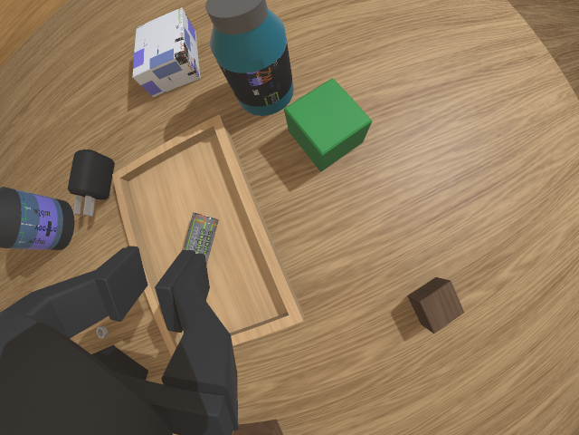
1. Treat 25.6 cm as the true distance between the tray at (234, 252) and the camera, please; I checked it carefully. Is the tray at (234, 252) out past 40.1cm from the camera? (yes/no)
no
